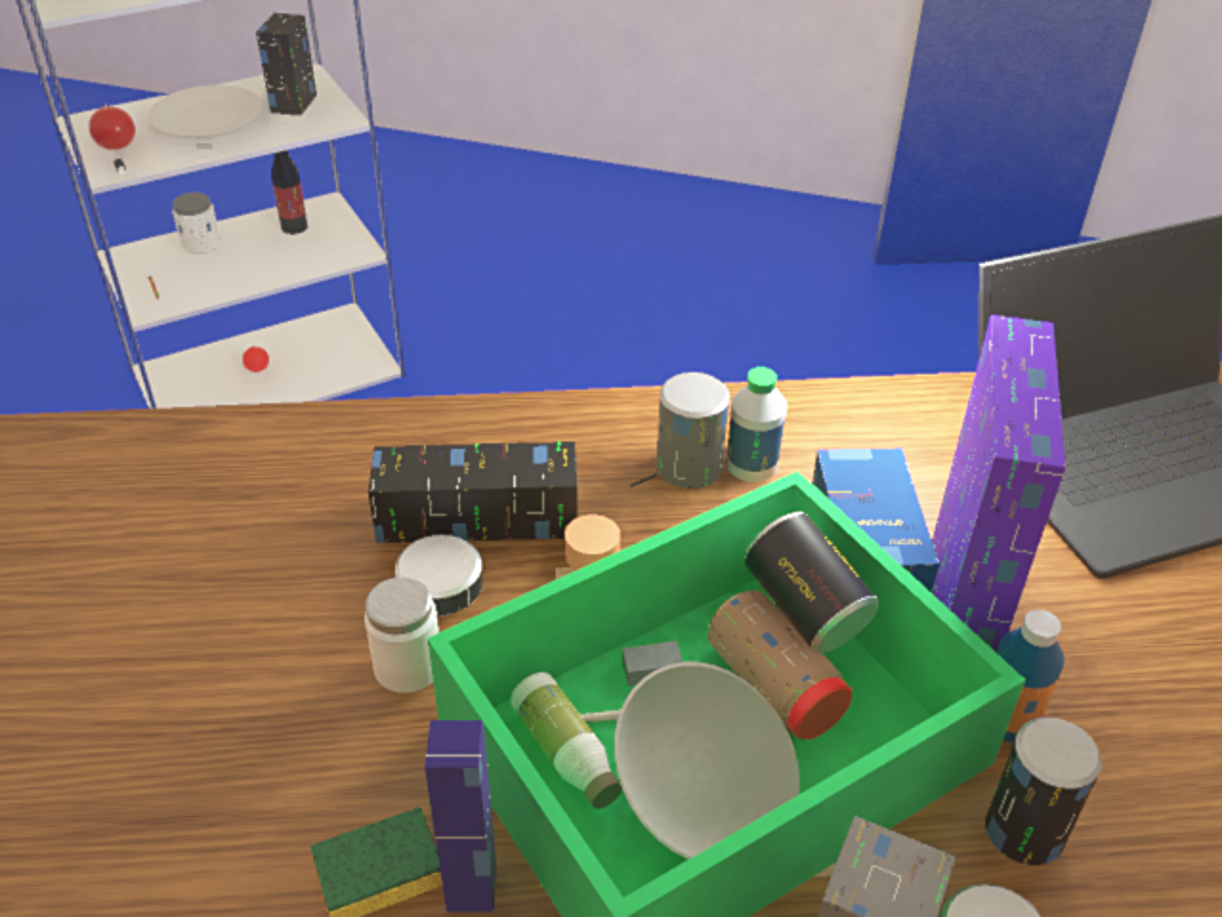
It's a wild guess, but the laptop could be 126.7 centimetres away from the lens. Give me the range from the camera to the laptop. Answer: 146.5 centimetres
